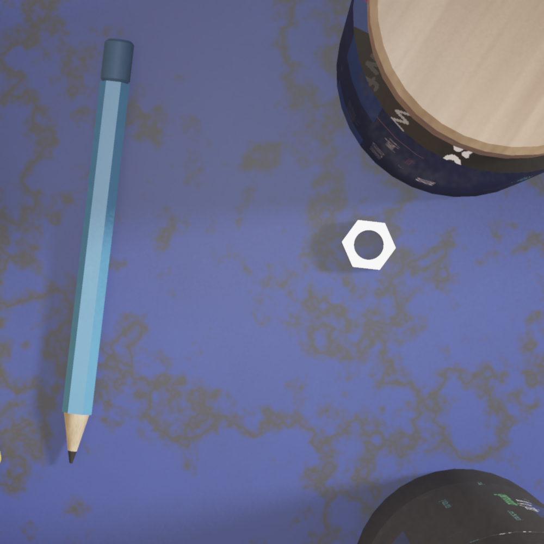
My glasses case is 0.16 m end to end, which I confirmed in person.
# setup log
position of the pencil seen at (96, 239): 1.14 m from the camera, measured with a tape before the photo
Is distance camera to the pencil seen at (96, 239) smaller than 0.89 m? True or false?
False
